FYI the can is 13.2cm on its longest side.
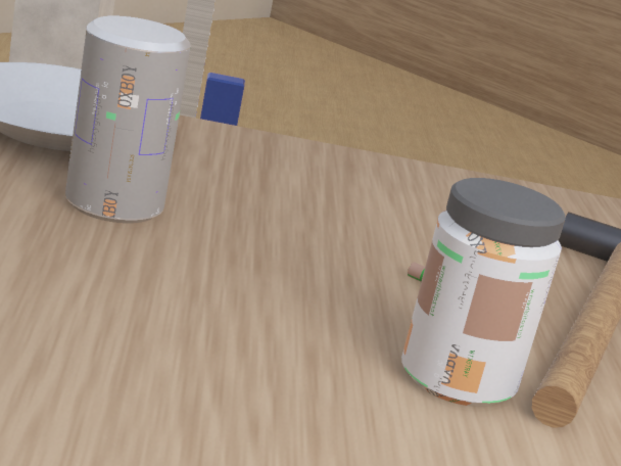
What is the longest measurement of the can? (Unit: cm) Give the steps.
True size = 13.2 cm (as stated)
There's nothing to calculate: the length is 13.2 cm.
